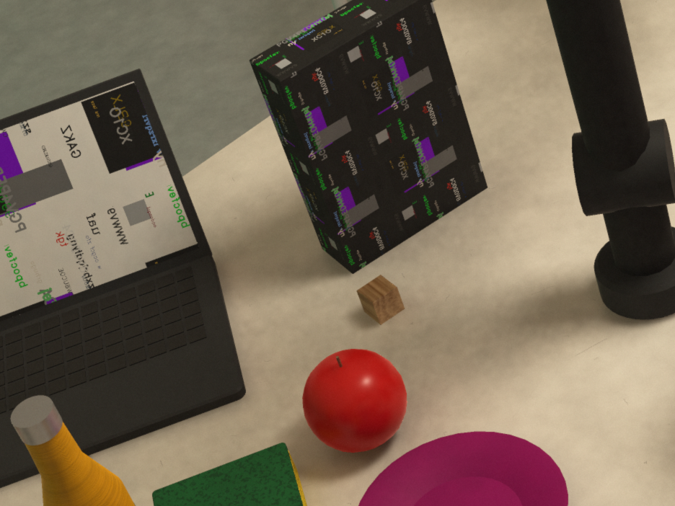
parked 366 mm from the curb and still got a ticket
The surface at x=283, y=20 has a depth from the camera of 3771 mm.
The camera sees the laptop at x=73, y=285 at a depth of 1554 mm.
